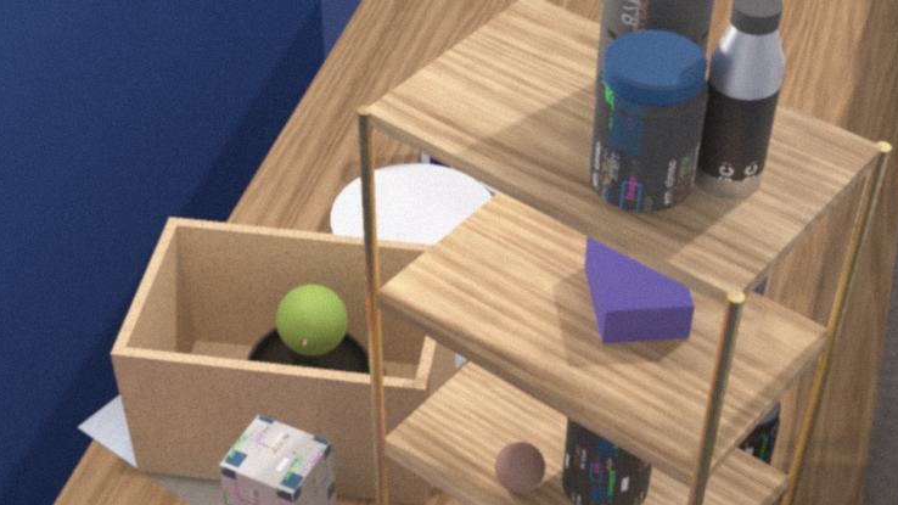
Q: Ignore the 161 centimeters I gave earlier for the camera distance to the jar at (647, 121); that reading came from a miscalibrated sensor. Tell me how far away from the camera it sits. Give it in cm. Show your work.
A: Real size ~ 11.4 cm
Edge pixels: (640, 212), (657, 31)
Size in pixels = sqrt((657 - 640)**2 + (212 - 31)**2) = 182 px
Focal length ~ 1490 px
Depth = focal length * real size / size in pixels = 1490 * 11.4 / 182 = 93.3 cm
